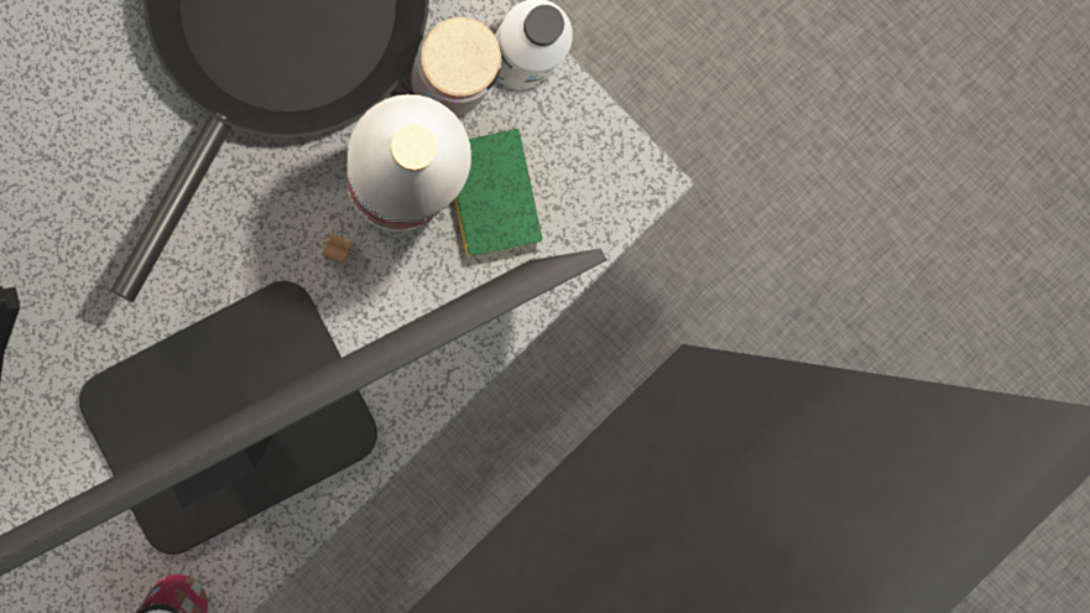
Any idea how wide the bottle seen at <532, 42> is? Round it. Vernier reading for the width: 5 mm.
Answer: I think there's been a mix-up: it looks like 5 cm, not 5 mm.
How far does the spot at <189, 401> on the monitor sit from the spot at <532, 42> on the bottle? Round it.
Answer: roughly 42 cm
